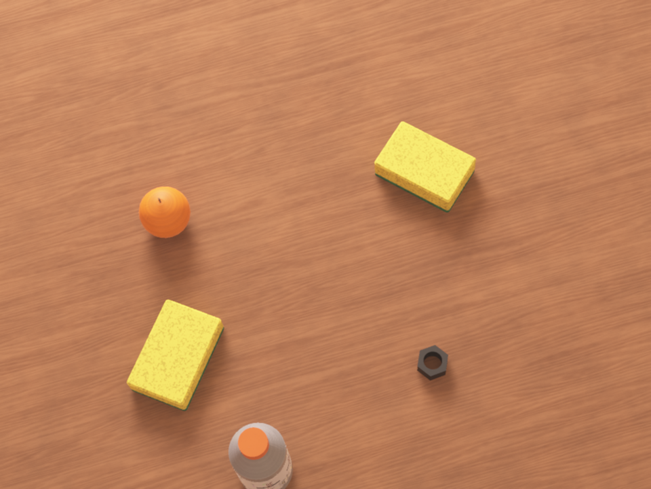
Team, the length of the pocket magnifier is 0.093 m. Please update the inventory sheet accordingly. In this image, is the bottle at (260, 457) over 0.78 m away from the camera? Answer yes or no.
yes
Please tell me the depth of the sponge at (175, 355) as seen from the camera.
1.35 m
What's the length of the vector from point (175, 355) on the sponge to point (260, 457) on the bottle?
0.2 m
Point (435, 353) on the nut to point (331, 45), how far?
0.43 m
